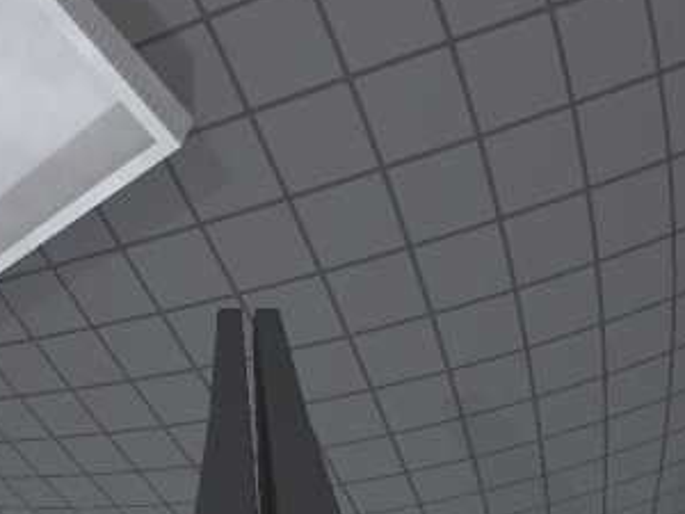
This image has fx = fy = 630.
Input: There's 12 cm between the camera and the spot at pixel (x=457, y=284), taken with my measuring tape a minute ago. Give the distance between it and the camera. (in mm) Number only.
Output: 120
